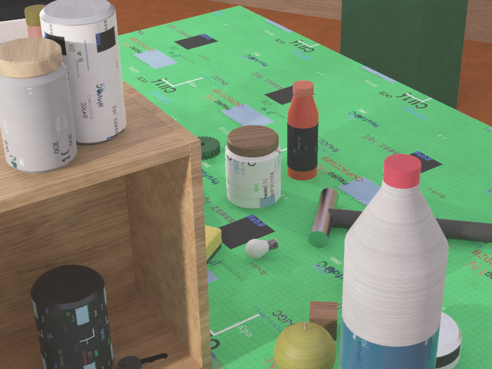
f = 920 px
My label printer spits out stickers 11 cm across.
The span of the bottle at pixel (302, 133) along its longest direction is 14.8 cm.
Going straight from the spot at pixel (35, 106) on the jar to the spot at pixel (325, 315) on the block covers 42.5 cm.
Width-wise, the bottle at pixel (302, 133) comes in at 4.4 cm.
